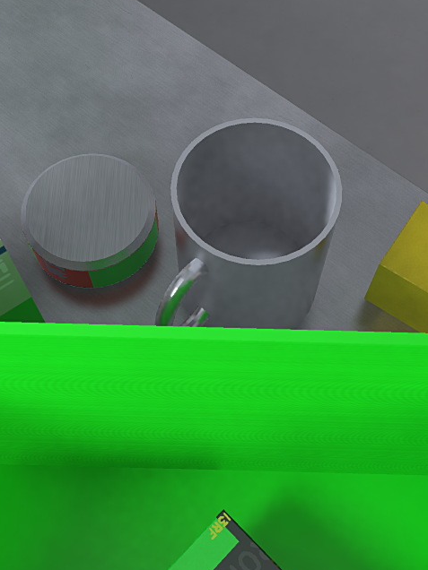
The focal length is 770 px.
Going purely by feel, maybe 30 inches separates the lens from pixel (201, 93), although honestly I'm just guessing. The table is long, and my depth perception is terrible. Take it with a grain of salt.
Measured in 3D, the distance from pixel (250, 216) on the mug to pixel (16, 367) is 10 inches.
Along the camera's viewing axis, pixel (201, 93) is 22 inches out.
